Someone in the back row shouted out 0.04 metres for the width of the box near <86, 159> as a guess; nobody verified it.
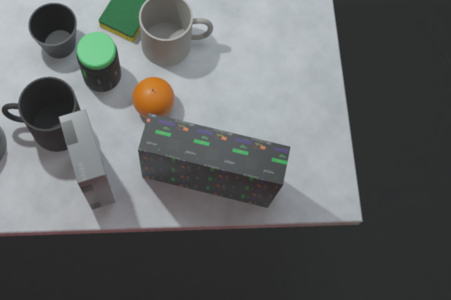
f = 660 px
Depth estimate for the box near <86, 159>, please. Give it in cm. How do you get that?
True size ≈ 4.1 cm
Endpoints: (72, 164), (100, 155)
Size in the image = sqrt((100 - 72)^2 + (164 - 155)^2) = 29 px
Depth = focal length * true size / size in the image = 660 * 4.1 / 29 = 93.3 cm
